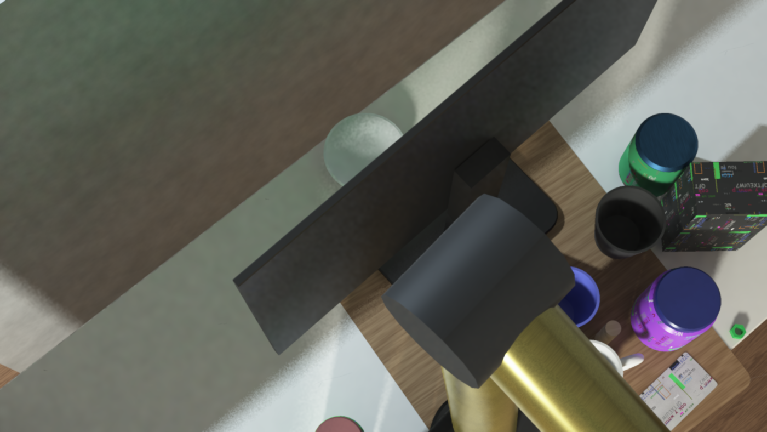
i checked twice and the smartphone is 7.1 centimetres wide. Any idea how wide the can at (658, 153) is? 7 centimetres.
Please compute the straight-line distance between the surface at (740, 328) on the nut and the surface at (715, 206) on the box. 20.1 centimetres.
